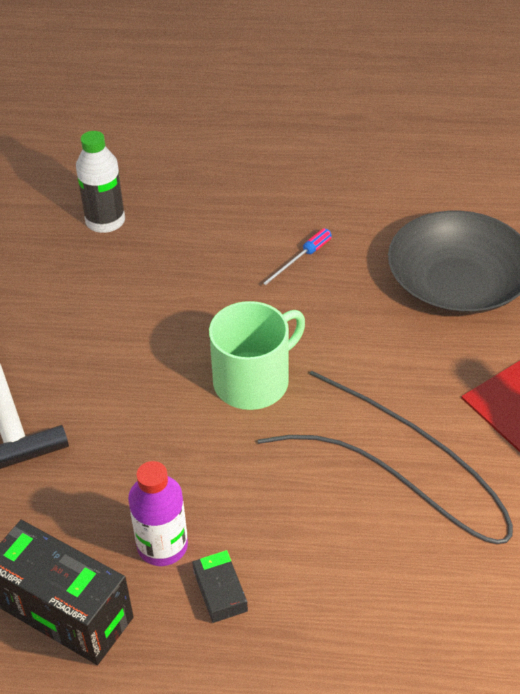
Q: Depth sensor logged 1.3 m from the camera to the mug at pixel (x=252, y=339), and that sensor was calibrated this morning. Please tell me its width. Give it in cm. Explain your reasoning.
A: Depth ≈ 130.0 cm (given)
Opposite edges: (211, 347), (287, 363)
Size in the image = sqrt((287 - 211)^2 + (363 - 347)^2) = 78 px
Focal length ≈ 1150 px
True size = depth * size in the image / focal length = 130.0 * 78 / 1150 = 8.8 cm
